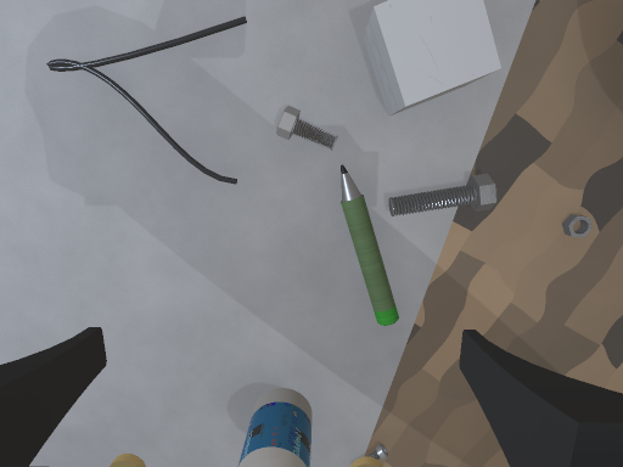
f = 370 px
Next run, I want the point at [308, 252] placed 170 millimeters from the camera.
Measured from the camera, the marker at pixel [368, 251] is 222 millimeters away.
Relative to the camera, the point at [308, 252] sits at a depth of 238 millimeters.
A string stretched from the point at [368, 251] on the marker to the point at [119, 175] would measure 161 millimeters.
